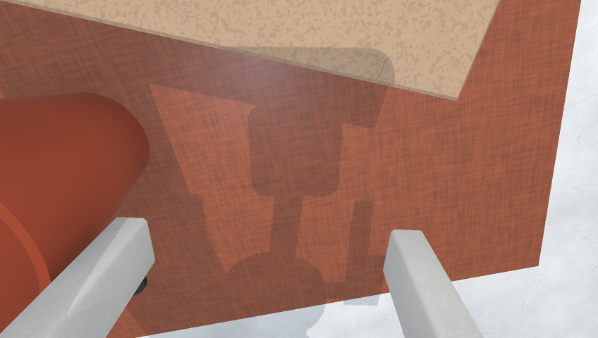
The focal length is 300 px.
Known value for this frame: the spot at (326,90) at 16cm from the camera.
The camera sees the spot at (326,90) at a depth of 16cm.
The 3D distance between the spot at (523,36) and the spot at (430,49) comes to 12cm.
